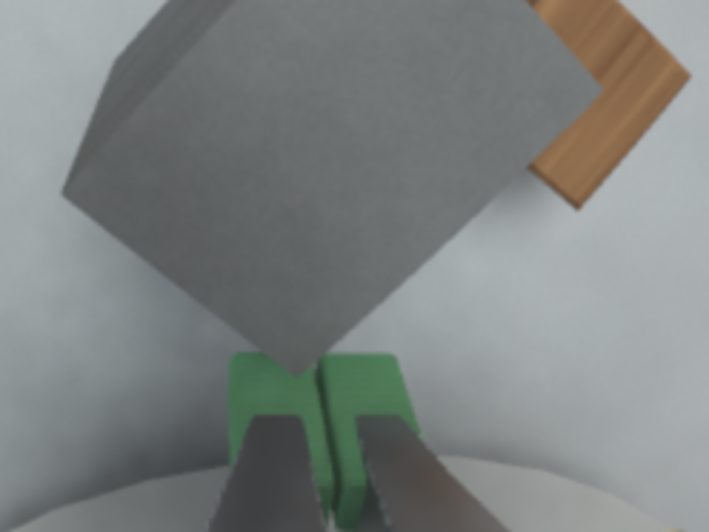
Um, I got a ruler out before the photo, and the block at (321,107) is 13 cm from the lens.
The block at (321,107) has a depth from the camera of 13 cm.
